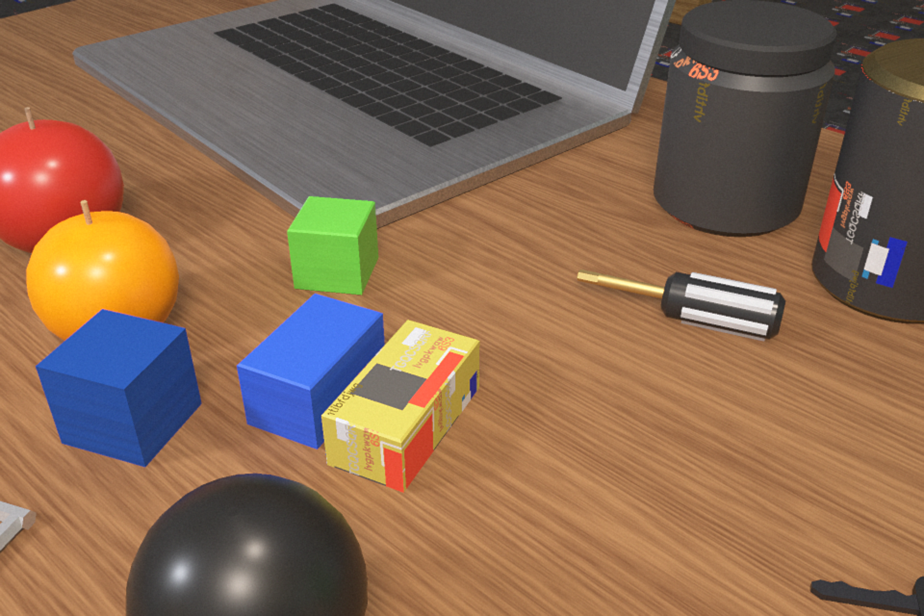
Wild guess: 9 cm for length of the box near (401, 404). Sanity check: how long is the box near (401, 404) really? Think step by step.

Depth ~ 36.0 cm
Edge pixels: (349, 472), (450, 332)
Size in pixels = sqrt((450 - 349)**2 + (472 - 332)**2) = 173 px
Focal length ~ 930 px
Actual size = depth * size in pixels / focal length = 36.0 * 173 / 930 = 6.7 cm
